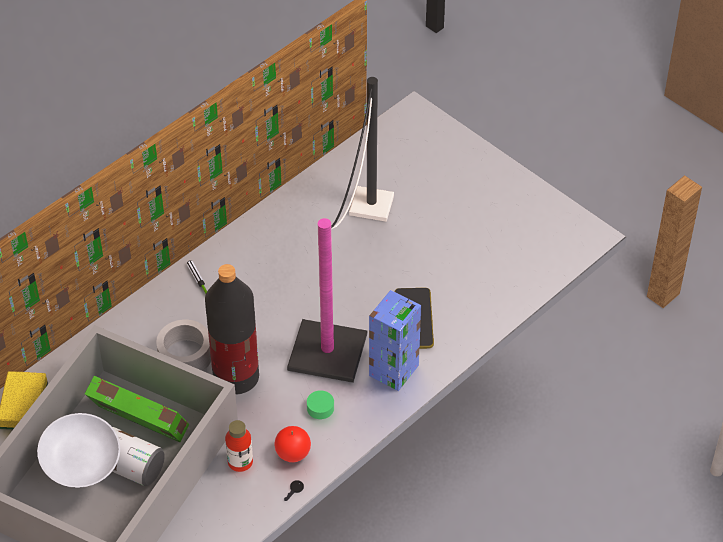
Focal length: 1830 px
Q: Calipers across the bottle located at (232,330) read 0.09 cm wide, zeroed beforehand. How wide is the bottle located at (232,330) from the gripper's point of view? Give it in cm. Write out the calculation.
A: 0.09 cm can't be right, so I'll go by the picture.
Depth: about 331.9 cm
Endpoints: (208, 331), (255, 326)
Apparent size = sqrt((255 - 208)^2 + (331 - 326)^2) = 47 px
True size = depth * apparent size / focal length = 331.9 * 47 / 1830 = 8.5 cm
